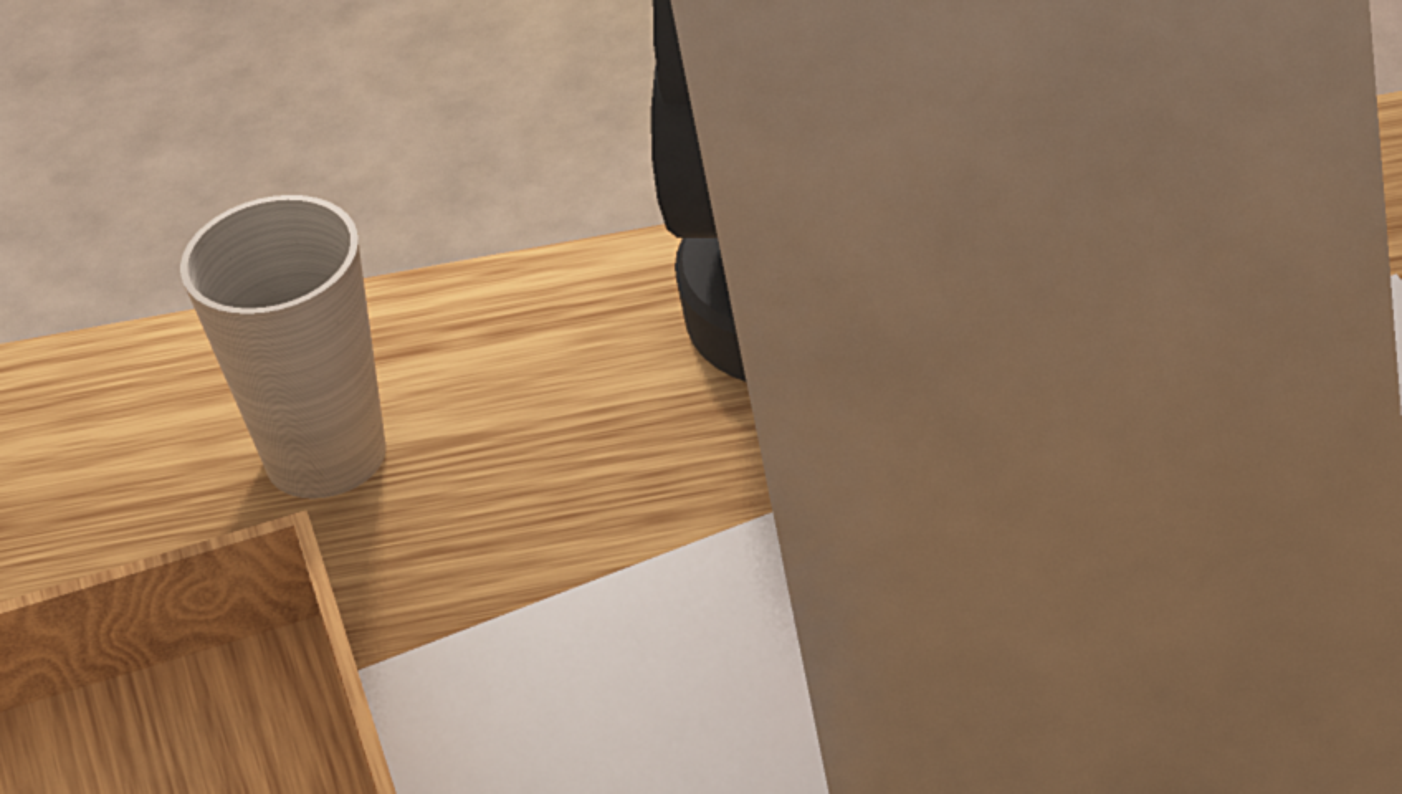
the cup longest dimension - 13 centimetres
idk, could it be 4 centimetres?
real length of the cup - 13 centimetres
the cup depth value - 194 centimetres
